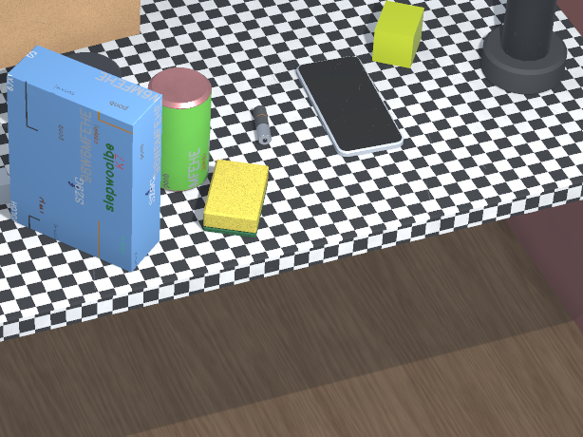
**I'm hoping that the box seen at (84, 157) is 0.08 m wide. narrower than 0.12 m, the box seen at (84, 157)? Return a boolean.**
false

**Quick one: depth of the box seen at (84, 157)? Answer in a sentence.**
Its depth is about 2.46 m.

